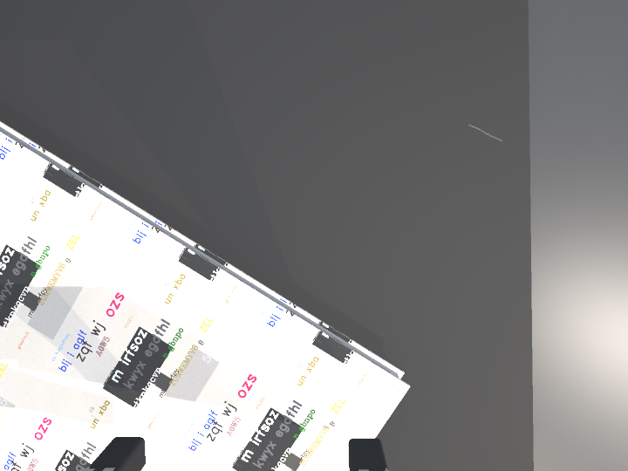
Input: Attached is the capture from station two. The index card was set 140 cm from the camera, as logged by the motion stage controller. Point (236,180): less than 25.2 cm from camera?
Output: yes
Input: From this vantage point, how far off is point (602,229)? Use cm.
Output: about 14 cm
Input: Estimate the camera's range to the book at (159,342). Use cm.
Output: about 13.5 cm
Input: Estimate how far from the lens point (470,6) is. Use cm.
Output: about 13.2 cm
